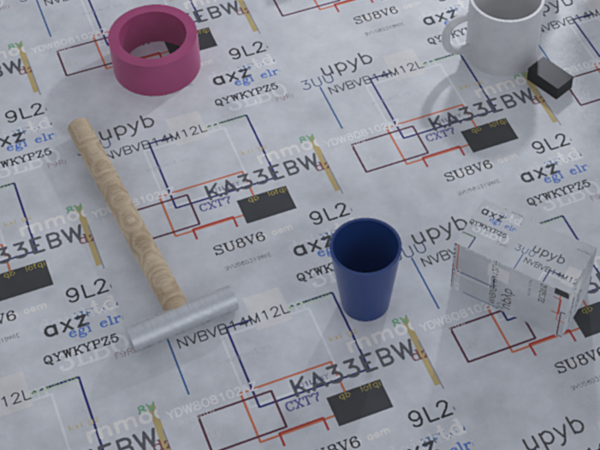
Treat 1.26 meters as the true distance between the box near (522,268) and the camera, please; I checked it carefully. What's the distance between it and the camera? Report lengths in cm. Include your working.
Depth: about 126.0 cm (your figure)
So the depth is 126.0 cm.
